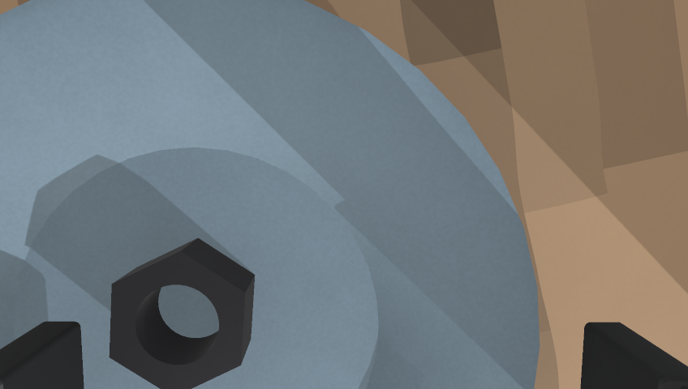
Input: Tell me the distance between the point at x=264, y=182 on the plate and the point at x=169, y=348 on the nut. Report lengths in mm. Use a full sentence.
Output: Between the point at x=264, y=182 on the plate and the point at x=169, y=348 on the nut, the distance is 40 mm.
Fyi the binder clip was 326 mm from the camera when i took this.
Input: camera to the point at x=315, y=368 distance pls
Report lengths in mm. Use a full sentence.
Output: The point at x=315, y=368 sits 114 mm from the camera.
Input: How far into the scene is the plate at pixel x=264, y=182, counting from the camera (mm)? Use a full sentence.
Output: The distance from the camera to the plate at pixel x=264, y=182 is 109 mm.
